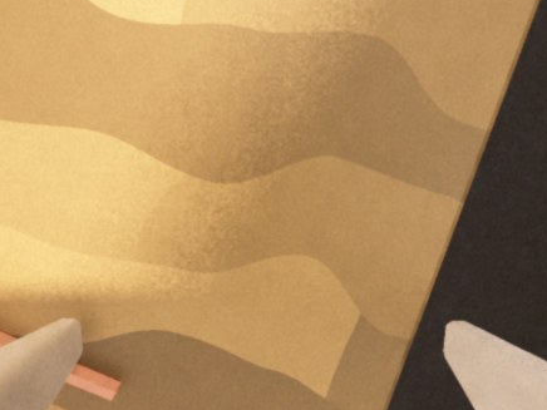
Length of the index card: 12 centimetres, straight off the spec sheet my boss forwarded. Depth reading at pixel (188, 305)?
Approximately 10 centimetres
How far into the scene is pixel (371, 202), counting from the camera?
Approximately 10 centimetres
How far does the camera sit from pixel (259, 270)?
Approximately 10 centimetres
